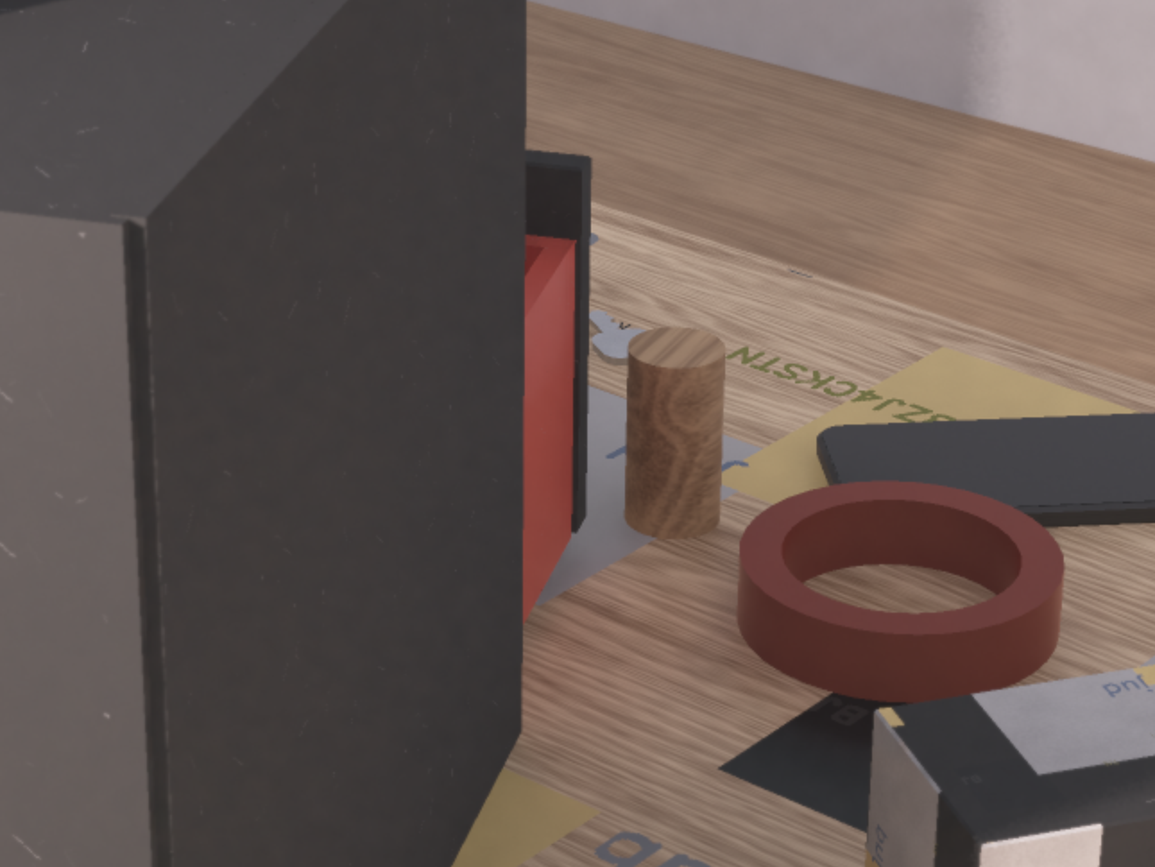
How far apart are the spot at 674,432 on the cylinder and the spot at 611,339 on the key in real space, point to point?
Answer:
15.7 cm
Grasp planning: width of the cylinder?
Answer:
3.1 cm
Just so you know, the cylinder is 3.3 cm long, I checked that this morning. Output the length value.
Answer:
3.3 cm
